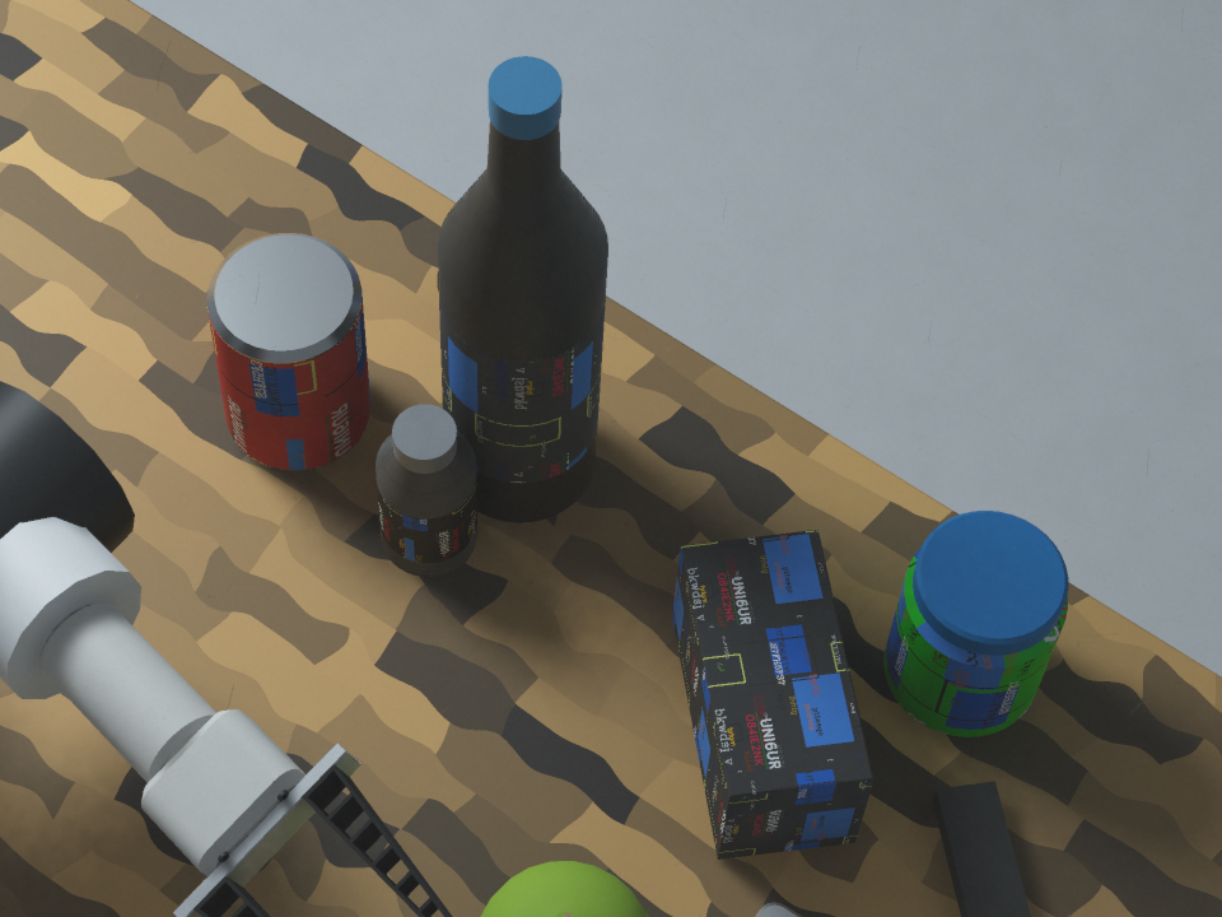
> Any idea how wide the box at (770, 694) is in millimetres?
The physical width of the box at (770, 694) comes out to 78 mm.
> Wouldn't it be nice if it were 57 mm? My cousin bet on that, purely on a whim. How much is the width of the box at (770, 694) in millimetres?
Measured across, the box at (770, 694) comes to 78 mm.
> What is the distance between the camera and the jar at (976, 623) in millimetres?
The camera sees the jar at (976, 623) at a depth of 1193 mm.
